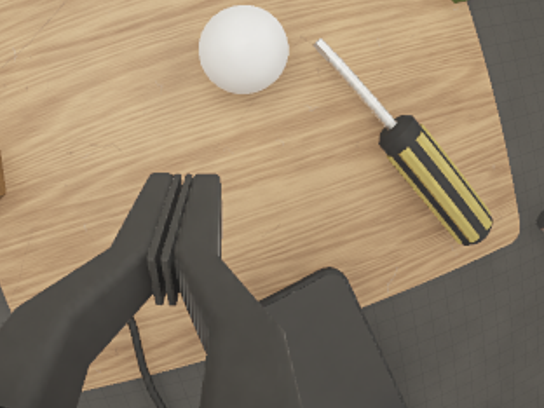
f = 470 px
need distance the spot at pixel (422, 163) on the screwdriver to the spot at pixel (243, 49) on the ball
101 mm
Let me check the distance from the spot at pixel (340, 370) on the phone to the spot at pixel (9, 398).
211 mm
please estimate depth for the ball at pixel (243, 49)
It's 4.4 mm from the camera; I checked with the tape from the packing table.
About 178 mm, going by the photo. Is 4.4 mm a typo?
